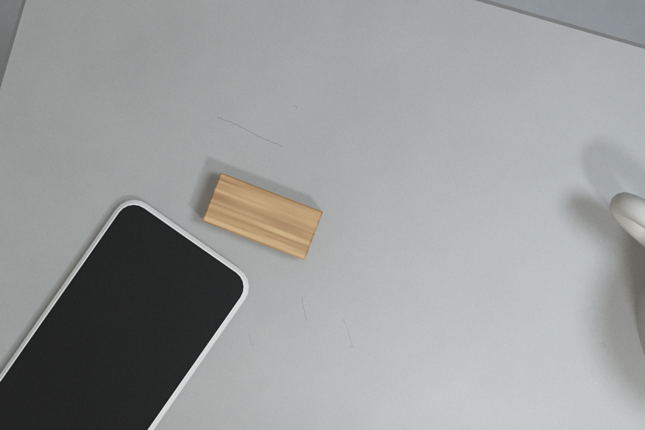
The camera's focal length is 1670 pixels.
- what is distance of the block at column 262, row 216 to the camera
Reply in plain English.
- Somewhere near 27.9 in.
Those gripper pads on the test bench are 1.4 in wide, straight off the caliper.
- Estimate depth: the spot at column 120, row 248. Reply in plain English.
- Depth: 28.3 in.
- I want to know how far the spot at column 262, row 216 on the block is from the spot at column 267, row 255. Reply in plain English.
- Around 1 in.
